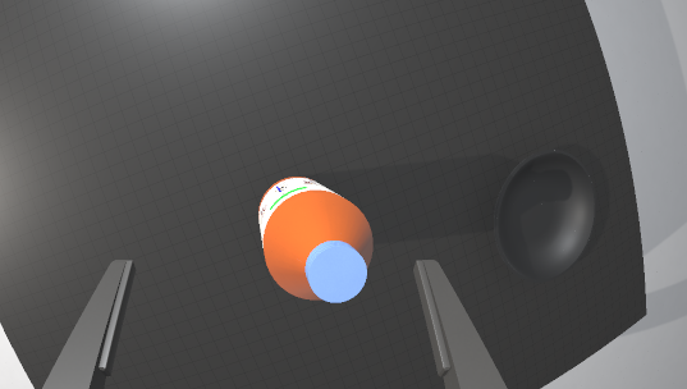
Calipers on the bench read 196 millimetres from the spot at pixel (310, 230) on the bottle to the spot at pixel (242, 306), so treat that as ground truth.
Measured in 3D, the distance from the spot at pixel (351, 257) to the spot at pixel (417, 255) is 229 millimetres.
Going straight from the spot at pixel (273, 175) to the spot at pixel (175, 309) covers 158 millimetres.
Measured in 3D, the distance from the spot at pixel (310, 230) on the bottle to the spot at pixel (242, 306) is 196 millimetres.
